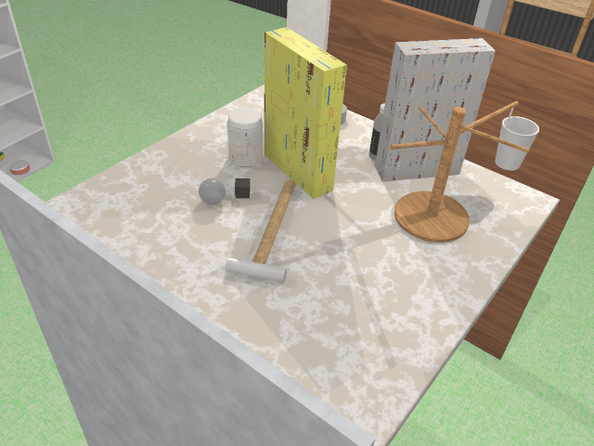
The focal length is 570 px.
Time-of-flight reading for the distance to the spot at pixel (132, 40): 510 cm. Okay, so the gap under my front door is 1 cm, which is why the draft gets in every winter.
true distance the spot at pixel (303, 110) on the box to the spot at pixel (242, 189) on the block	28 cm.
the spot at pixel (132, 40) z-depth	510 cm.
